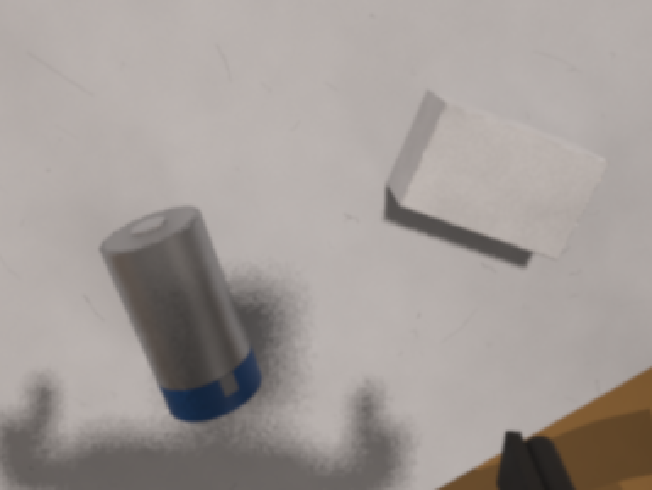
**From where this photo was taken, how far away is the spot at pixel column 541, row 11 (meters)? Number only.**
0.227

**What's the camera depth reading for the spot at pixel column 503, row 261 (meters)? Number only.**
0.255

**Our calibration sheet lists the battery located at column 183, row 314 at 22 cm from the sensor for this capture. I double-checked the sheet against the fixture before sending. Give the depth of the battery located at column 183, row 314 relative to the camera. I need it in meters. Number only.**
0.22

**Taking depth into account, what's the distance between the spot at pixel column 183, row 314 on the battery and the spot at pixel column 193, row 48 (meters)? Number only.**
0.082

